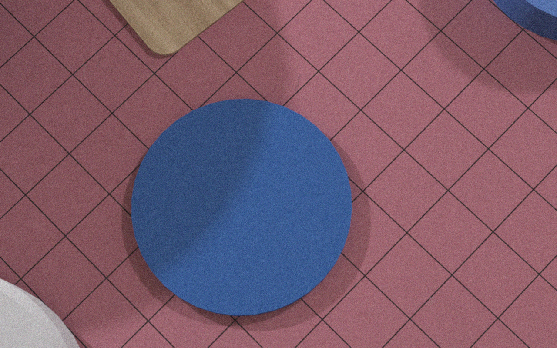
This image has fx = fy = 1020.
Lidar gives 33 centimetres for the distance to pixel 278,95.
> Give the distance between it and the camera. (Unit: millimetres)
330 mm
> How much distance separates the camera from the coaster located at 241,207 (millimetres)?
approx. 319 mm
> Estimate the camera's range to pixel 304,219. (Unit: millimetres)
approx. 317 mm
